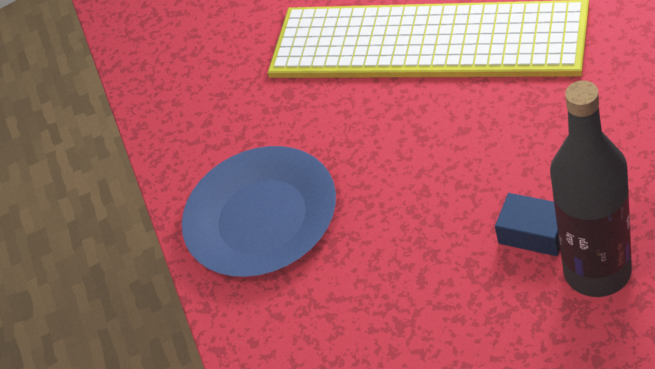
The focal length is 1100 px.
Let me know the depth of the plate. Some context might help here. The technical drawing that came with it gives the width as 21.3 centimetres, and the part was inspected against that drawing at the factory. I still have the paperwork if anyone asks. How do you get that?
Actual span ~ 21.3 cm (as stated)
Opposite edges: (184, 242), (332, 179)
Span in the image = sqrt((332 - 184)**2 + (242 - 179)**2) = 161 px
Depth = focal length * actual span / span in the image = 1100 * 21.3 / 161 = 145.5 cm
